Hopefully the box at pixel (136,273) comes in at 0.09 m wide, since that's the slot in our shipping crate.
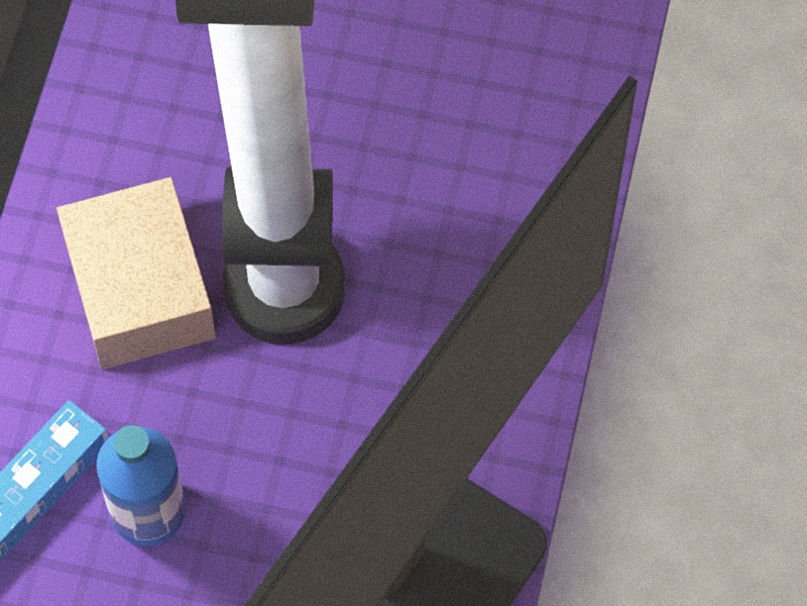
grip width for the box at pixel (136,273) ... 0.11 m
